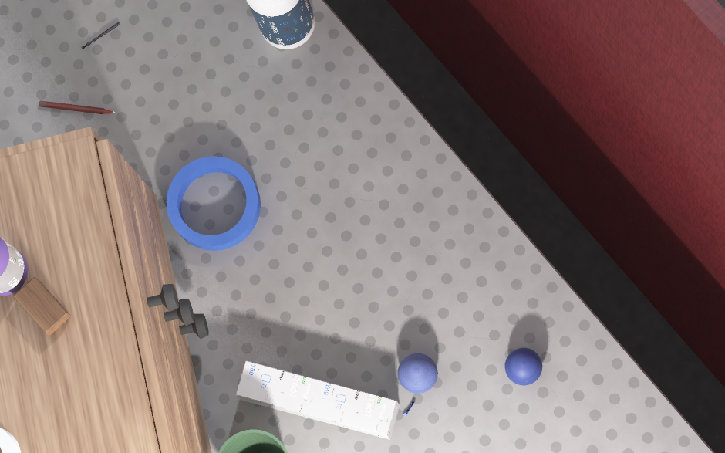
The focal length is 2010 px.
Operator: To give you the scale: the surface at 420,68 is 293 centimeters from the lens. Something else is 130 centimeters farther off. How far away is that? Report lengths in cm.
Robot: 423 centimeters
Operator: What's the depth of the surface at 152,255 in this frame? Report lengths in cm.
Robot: Approx. 211 centimeters
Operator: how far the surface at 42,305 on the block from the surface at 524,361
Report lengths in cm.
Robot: Approx. 53 centimeters
